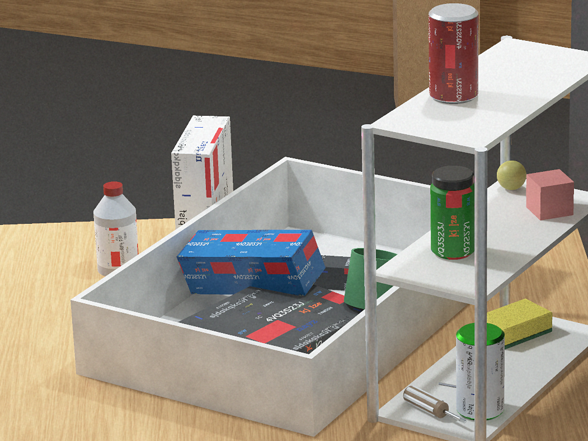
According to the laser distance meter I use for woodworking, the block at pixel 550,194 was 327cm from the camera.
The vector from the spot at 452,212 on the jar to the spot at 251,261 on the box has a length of 43cm.
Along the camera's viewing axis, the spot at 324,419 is 321cm out.
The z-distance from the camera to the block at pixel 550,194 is 327cm.
